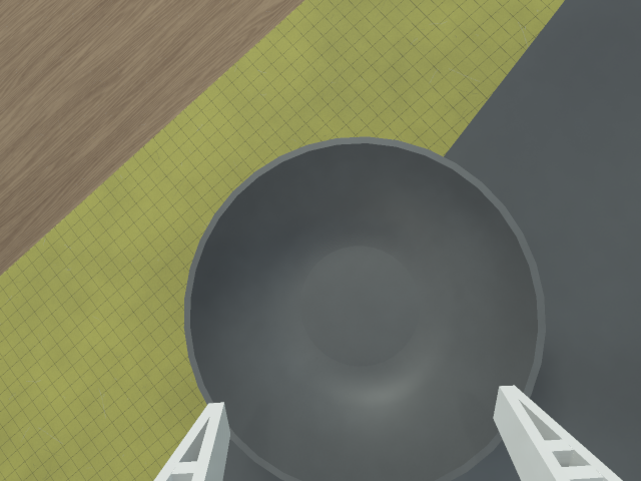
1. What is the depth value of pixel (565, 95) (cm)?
Looks like 22.2cm.
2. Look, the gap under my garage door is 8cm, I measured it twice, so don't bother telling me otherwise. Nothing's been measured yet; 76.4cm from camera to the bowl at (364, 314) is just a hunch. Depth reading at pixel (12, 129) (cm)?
That's 128.4cm.
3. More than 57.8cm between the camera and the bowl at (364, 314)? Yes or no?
No
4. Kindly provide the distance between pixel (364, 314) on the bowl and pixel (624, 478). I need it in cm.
roughly 14.7cm
